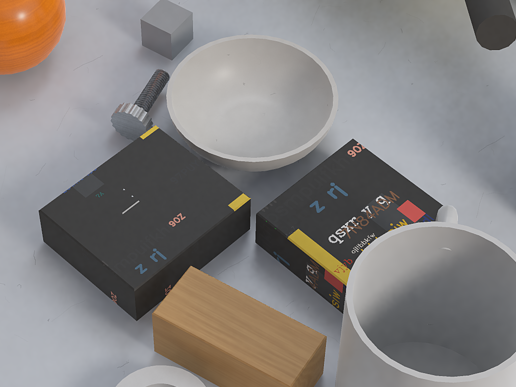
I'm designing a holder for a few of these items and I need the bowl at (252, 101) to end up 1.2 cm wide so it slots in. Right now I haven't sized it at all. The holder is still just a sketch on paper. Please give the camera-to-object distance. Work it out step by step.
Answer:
Real size ≈ 9.9 cm
Edge pixels: (166, 103), (337, 103)
Apparent size = 337 - 166 = 171 px
Focal length ≈ 1460 px
Distance = focal length * real size / apparent size = 1460 * 9.9 / 171 = 84.5 cm
